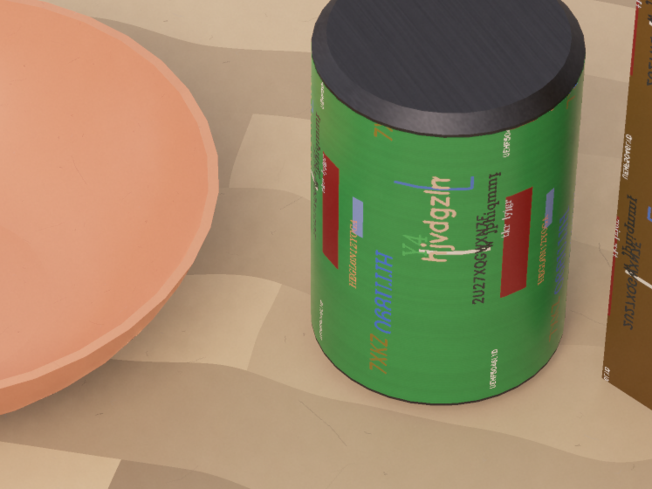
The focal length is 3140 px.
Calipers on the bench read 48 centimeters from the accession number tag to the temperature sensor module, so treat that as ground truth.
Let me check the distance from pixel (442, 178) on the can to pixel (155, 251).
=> 11.3 centimeters.
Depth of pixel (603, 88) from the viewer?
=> 99.6 centimeters.
